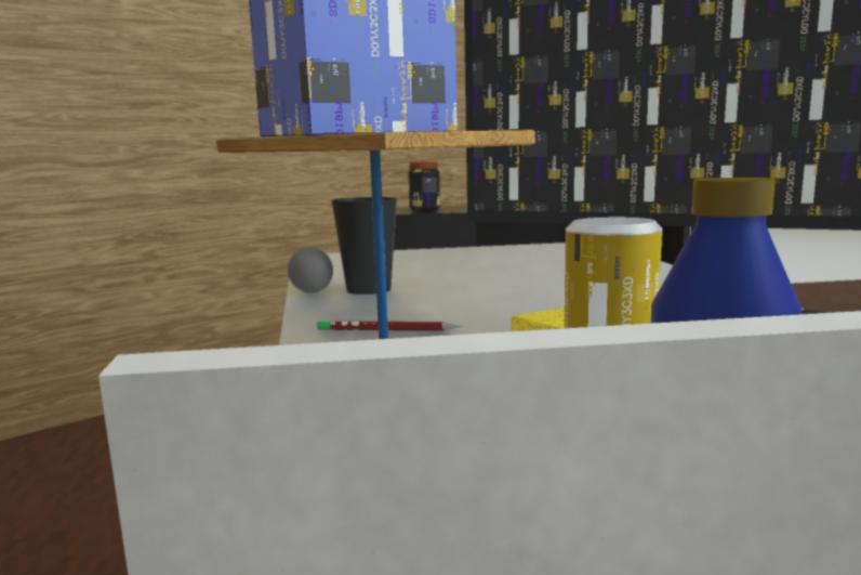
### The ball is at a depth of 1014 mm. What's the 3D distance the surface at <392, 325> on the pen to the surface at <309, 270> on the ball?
236 mm.

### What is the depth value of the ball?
1014 mm.

